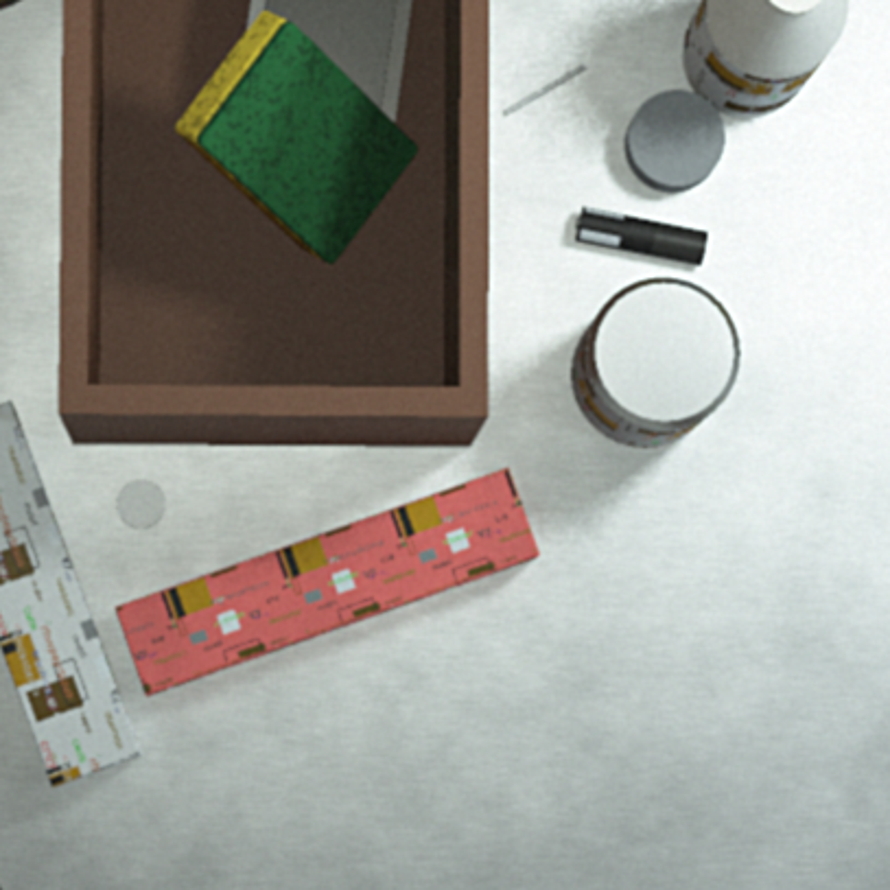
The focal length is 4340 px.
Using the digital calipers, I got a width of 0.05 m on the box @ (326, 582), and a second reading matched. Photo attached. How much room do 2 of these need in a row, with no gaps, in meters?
0.1
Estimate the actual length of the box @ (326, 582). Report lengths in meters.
0.23
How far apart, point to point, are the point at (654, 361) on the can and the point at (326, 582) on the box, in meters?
0.22
